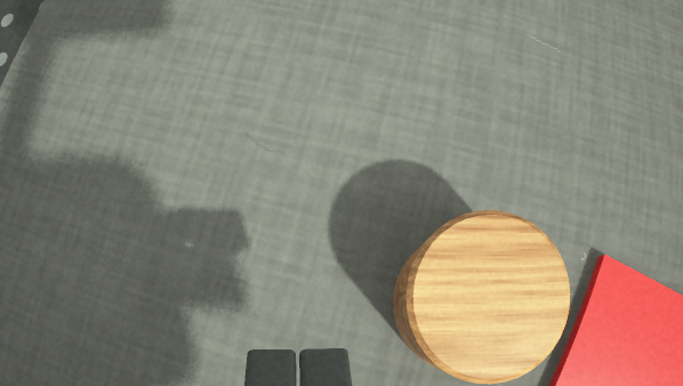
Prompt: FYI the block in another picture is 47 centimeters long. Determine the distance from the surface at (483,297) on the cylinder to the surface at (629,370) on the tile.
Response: 7 centimeters

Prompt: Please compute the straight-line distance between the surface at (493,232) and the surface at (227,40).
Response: 11.2 centimeters

